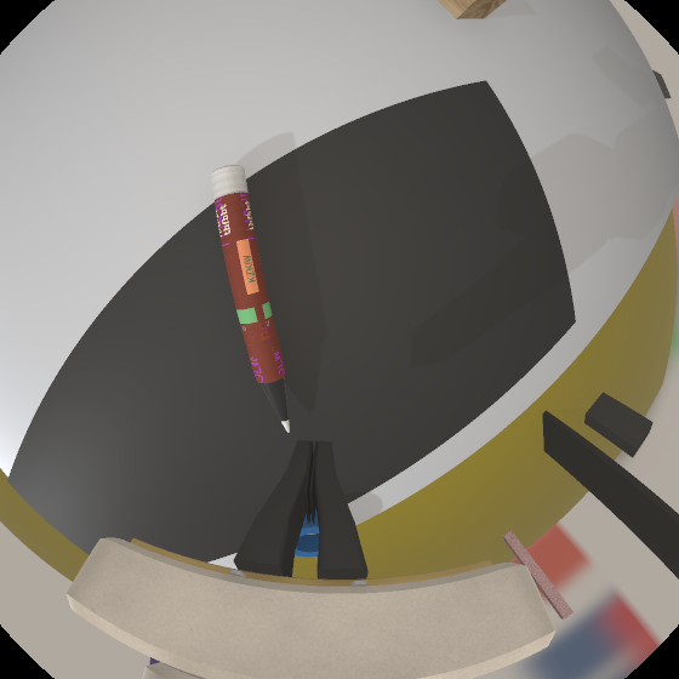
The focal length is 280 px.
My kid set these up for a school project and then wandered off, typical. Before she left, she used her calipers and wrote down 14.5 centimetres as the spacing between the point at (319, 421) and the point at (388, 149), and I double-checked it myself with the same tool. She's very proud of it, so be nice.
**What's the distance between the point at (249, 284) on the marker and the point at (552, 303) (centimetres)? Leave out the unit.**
19.8

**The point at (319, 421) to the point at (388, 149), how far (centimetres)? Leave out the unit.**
14.5

